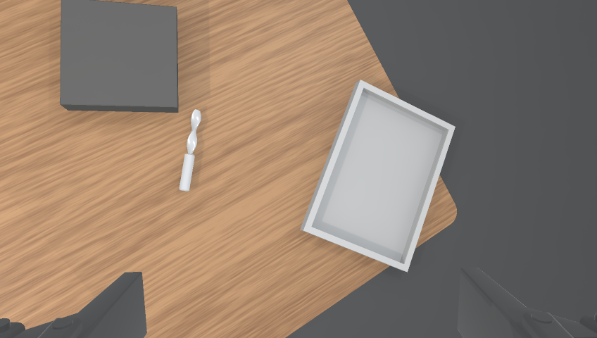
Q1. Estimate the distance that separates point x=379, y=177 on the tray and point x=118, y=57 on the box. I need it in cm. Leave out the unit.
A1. 28.8

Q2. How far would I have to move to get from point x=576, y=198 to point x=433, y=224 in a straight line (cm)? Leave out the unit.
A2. 20.9

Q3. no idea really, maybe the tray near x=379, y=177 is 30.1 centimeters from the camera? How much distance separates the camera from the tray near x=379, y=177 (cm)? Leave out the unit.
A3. 46.5

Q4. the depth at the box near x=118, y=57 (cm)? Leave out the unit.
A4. 38.3

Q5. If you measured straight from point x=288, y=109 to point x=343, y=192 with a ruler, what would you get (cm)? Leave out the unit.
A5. 10.6

